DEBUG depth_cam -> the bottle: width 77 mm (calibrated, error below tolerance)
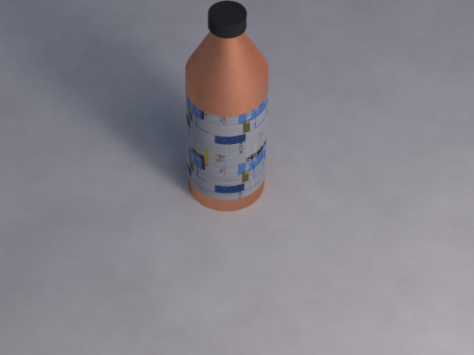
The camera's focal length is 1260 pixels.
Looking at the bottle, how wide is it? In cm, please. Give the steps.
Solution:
Physical size = 7.7 cm (your figure)
Answer: 7.7 cm
